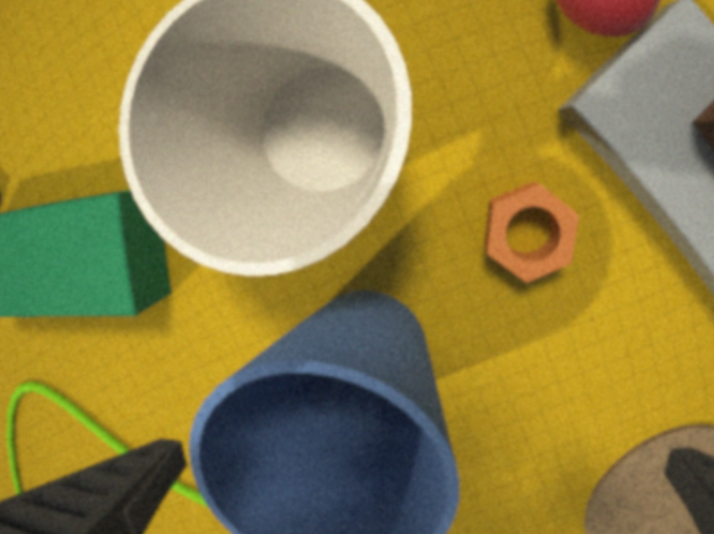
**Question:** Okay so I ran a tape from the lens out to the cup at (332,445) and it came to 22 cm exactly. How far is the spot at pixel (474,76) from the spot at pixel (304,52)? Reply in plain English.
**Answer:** The distance from the spot at pixel (474,76) to the spot at pixel (304,52) is 7.9 cm.

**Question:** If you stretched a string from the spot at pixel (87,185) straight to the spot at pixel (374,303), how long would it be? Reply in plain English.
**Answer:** The straight-line distance between the spot at pixel (87,185) and the spot at pixel (374,303) is 18.9 cm.

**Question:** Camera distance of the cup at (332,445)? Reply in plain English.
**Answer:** The cup at (332,445) has a depth from the camera of 22 cm.

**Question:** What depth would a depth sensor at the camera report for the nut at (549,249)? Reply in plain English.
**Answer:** The nut at (549,249) has a depth from the camera of 21.3 cm.

